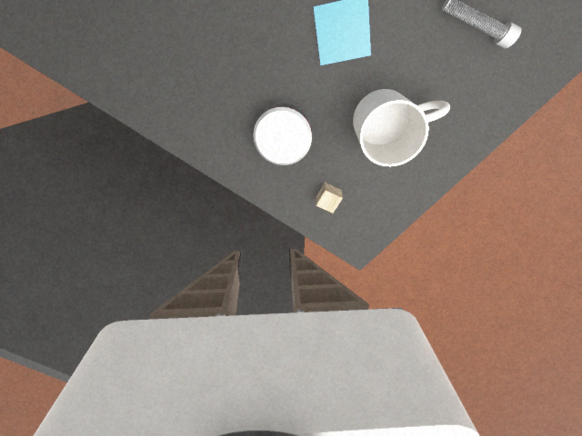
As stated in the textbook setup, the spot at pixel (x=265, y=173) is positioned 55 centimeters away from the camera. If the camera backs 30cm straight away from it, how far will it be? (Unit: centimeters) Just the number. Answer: 85
